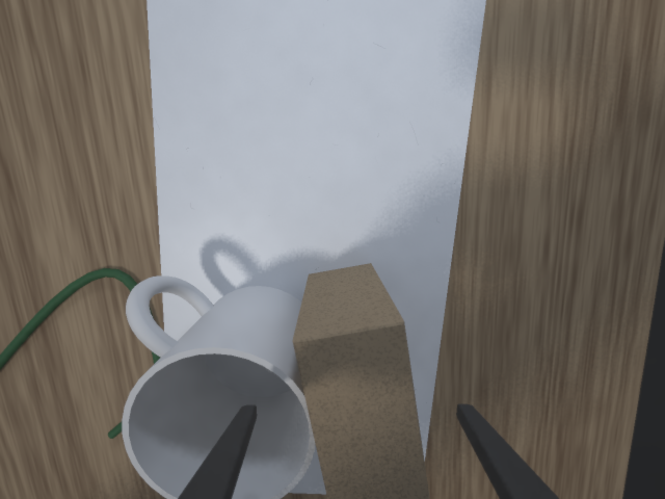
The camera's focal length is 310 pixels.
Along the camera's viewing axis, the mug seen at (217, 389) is 22.2 cm out.
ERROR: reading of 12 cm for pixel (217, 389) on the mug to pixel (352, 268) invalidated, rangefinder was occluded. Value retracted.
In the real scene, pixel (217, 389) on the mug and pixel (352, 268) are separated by 13.2 cm, point to point.
